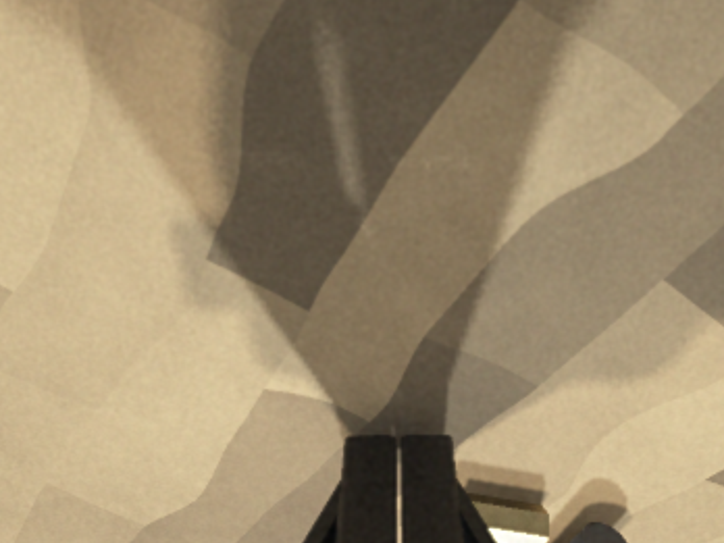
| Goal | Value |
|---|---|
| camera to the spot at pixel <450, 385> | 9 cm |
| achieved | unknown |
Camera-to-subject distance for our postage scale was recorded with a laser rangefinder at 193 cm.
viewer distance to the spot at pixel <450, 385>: 11 cm
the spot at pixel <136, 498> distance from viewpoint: 13 cm
